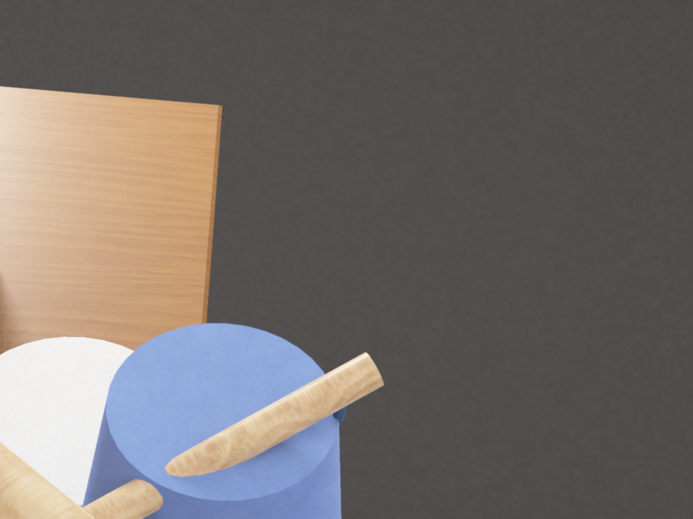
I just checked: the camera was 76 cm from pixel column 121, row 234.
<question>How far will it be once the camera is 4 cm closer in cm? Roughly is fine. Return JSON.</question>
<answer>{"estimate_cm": 72}</answer>
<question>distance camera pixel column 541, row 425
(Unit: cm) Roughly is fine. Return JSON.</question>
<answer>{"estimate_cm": 168}</answer>
